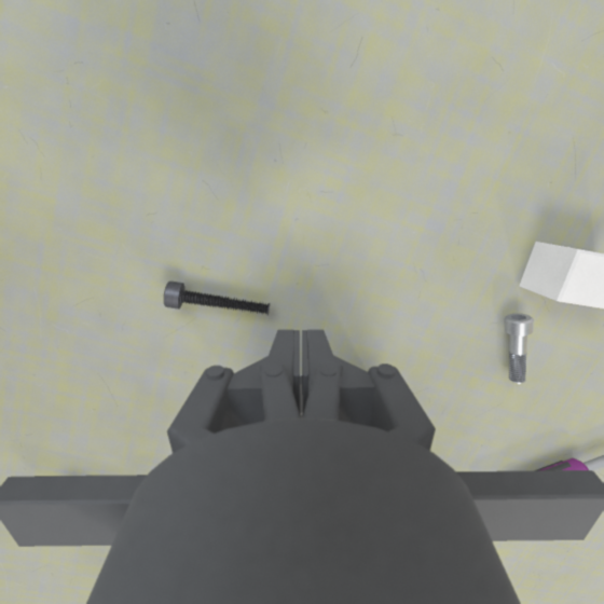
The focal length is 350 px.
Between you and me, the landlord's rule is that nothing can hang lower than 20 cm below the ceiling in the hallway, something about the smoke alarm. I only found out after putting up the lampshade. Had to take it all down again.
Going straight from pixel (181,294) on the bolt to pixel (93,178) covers 7 cm.
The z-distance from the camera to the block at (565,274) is 18 cm.
